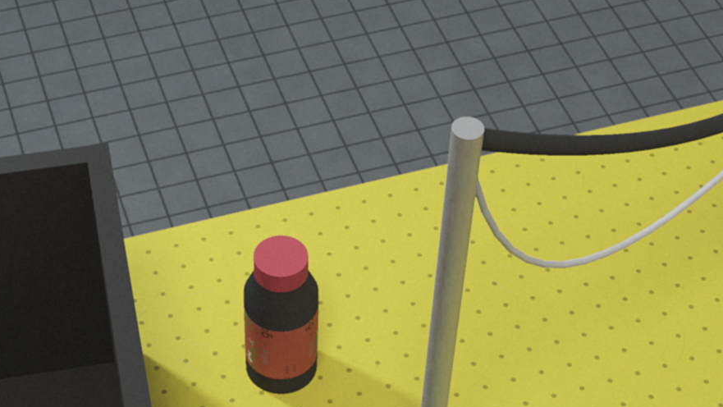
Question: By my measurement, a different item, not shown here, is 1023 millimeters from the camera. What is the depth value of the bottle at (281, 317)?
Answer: The camera is 850 millimeters from the bottle at (281, 317).

